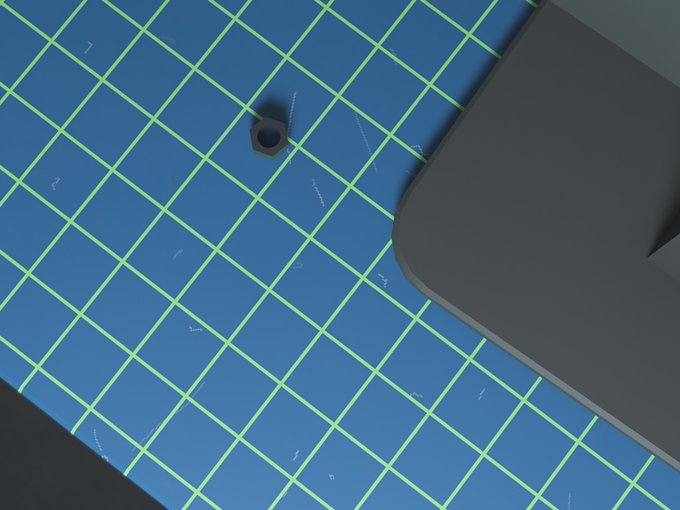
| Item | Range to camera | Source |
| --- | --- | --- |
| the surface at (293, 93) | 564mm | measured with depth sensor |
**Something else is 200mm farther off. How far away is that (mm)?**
764mm

